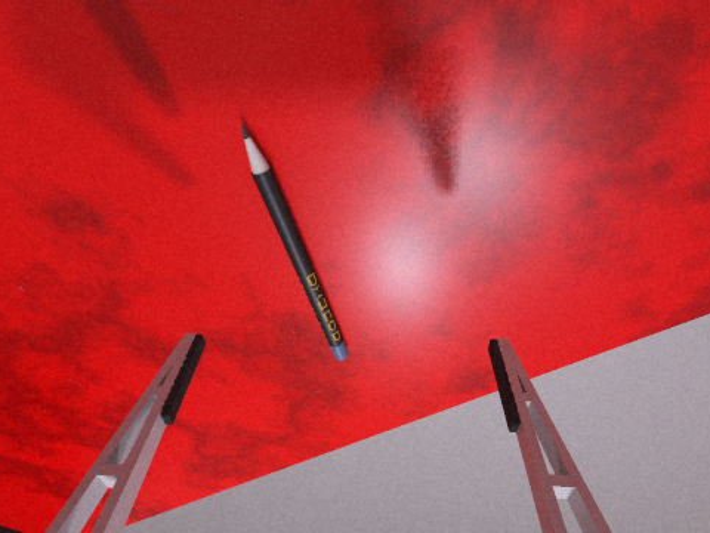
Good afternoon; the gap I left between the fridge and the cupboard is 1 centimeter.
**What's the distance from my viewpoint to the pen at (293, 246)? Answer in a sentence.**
Relative to the camera, the pen at (293, 246) sits at a depth of 19 centimeters.

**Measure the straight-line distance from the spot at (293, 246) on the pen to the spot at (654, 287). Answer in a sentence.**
Taking depth into account, the spot at (293, 246) on the pen and the spot at (654, 287) are 17.8 centimeters apart.

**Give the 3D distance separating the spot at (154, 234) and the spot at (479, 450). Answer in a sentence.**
From the spot at (154, 234) to the spot at (479, 450) it is 203.4 centimeters.

